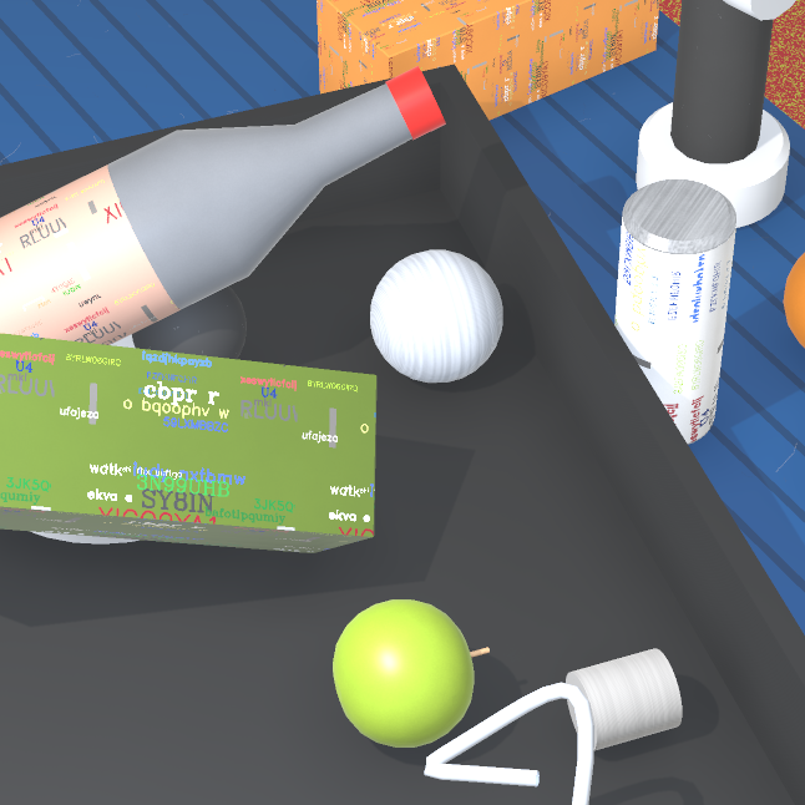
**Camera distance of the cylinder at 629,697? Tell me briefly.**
Somewhere near 114 centimeters.

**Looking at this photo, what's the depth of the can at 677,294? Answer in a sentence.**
I'd say 121.5 centimeters.

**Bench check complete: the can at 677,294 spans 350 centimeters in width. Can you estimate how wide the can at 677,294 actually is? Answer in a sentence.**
I think there's been a mix-up: it looks like 5.2 centimeters, not 350 centimeters.

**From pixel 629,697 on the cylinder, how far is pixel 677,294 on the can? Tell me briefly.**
Approximately 20.1 centimeters.

